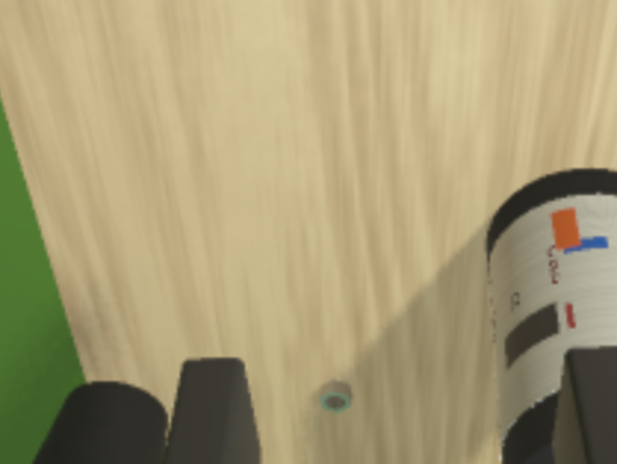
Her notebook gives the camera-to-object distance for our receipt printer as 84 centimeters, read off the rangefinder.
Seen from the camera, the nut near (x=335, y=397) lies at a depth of 42.1 centimeters.
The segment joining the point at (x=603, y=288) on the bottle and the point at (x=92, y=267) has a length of 19.9 centimeters.
